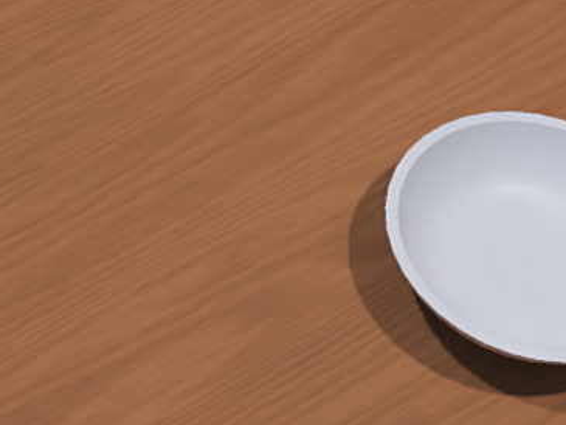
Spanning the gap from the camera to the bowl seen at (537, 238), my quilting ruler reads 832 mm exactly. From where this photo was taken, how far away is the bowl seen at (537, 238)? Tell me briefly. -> The camera is 832 mm from the bowl seen at (537, 238).
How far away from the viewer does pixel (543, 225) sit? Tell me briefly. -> That's 835 mm.
